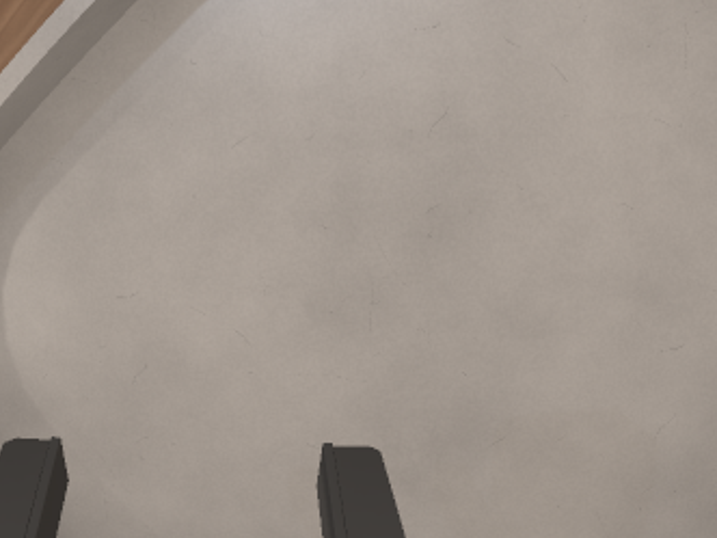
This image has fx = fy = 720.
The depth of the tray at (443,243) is 16 centimetres.
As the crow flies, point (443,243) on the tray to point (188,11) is 7.6 centimetres.
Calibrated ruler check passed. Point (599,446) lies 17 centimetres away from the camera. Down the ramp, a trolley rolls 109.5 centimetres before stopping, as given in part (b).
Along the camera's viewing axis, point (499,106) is 15 centimetres out.
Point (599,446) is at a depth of 17 centimetres.
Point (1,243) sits 16.4 centimetres from the camera.
